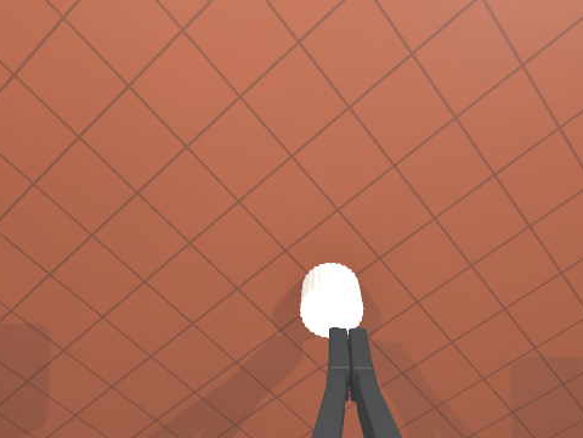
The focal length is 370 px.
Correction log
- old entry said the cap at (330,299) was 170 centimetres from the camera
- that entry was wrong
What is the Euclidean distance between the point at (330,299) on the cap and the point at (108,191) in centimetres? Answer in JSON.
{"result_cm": 10.3}
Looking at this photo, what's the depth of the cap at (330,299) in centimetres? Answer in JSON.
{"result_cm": 15.1}
